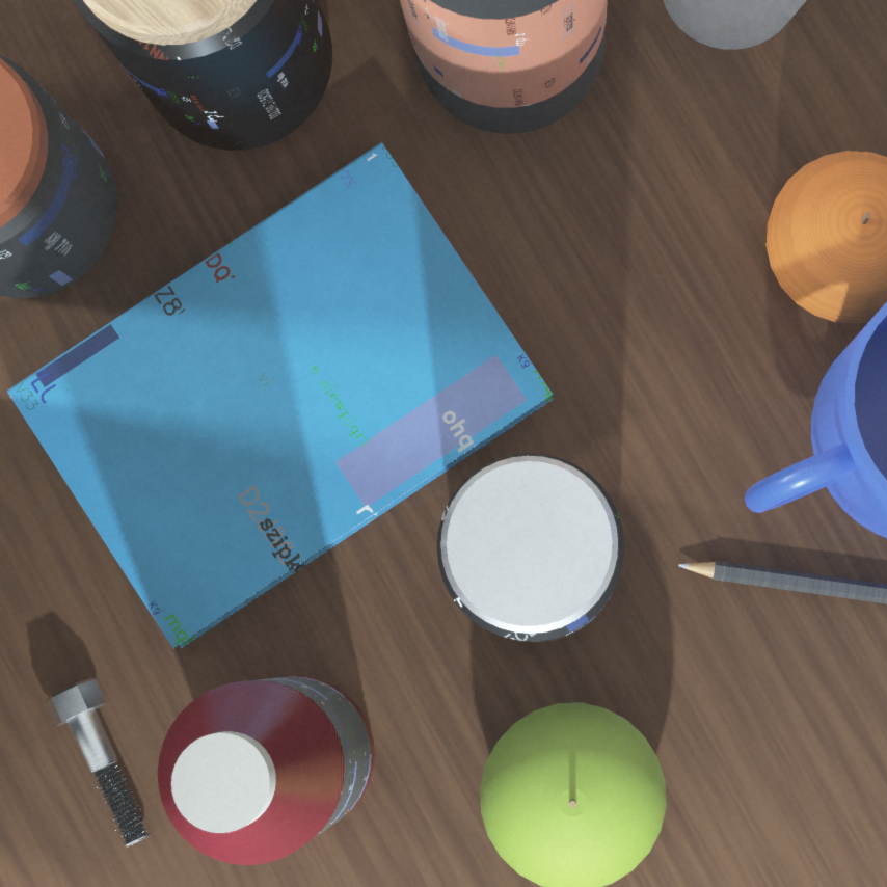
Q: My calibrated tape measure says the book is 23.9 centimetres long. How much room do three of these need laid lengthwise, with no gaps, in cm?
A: 71.7 centimetres
